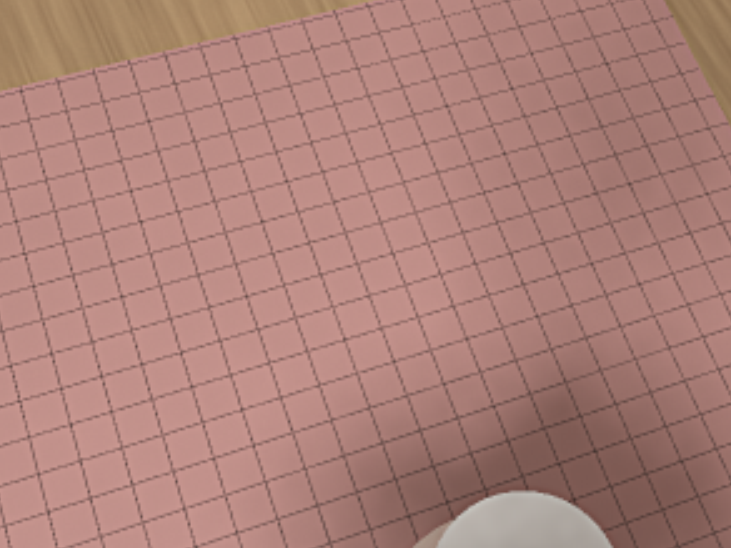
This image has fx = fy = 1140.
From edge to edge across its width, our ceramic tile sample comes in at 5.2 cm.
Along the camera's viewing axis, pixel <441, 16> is 38.9 cm out.
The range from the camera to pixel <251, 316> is 34 cm.
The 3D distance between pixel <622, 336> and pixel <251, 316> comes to 10.9 cm.
